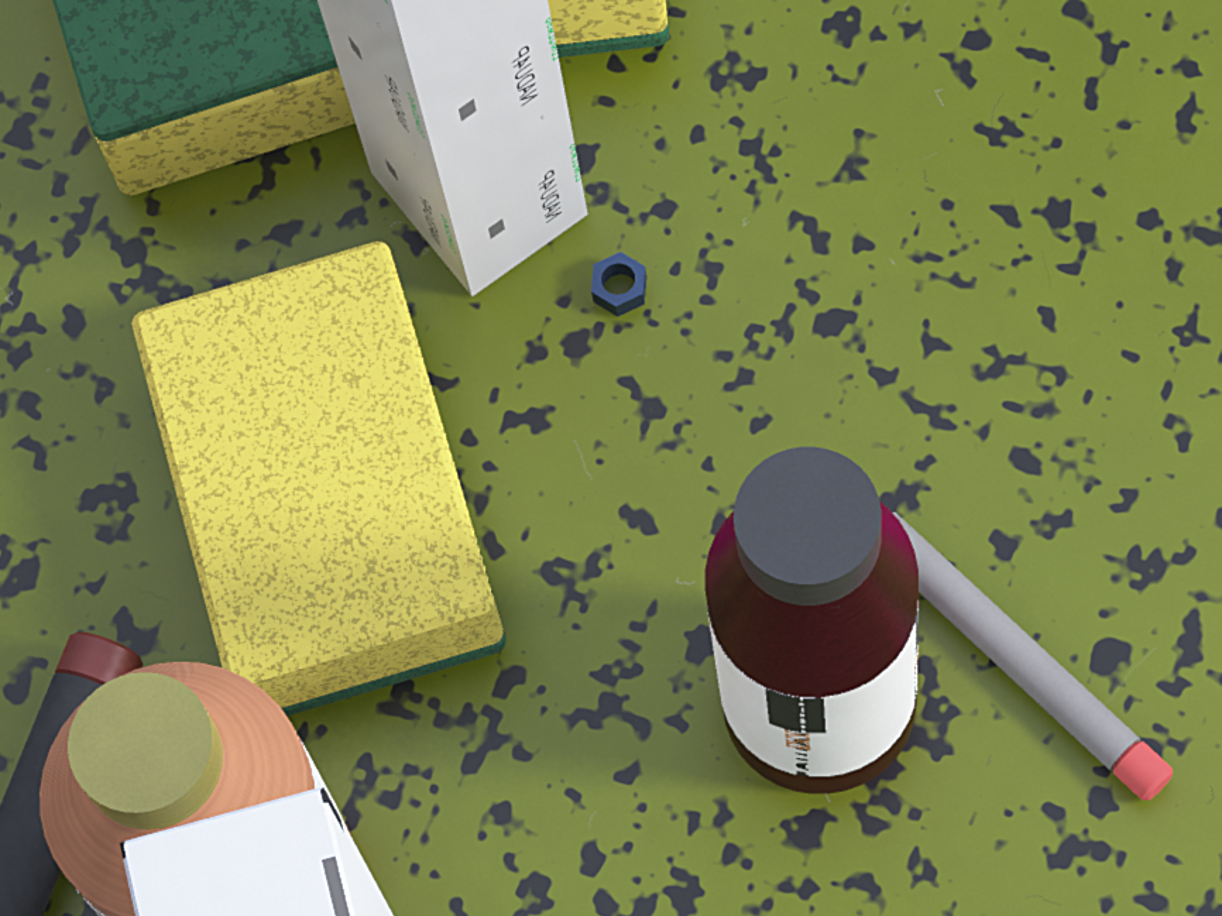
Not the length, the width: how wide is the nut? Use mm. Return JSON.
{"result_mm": 13}
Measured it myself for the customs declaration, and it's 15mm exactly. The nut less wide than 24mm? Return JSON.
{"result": true}
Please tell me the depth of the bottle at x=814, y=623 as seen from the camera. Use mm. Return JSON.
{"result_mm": 860}
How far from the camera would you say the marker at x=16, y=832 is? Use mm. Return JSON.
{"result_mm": 966}
